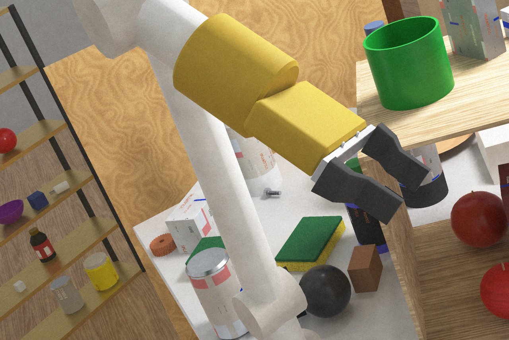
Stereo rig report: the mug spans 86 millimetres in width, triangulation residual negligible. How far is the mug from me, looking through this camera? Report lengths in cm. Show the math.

True span = 8.6 cm (given)
Edge pixels: (372, 75), (446, 52)
Span in the image = sqrt((446 - 372)^2 + (75 - 52)^2) = 77 px
Focal length: about 790 px
Distance from the camera = focal length * true span / span in the image = 790 * 8.6 / 77 = 88.2 cm
